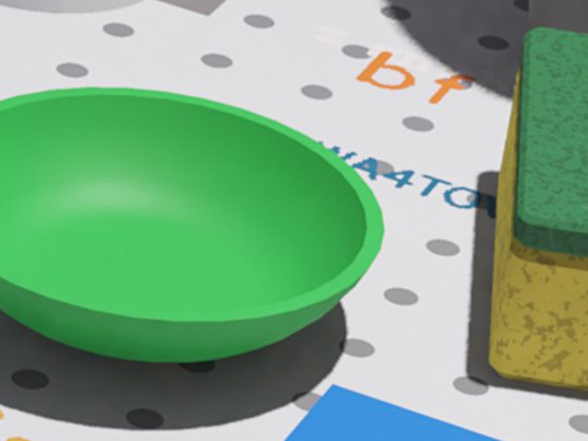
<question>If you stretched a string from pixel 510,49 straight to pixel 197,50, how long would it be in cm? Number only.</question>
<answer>6.3</answer>
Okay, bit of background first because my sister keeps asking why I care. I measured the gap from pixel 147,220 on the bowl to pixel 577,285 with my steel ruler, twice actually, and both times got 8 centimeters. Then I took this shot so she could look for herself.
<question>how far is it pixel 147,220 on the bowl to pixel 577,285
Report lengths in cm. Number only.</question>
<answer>8</answer>
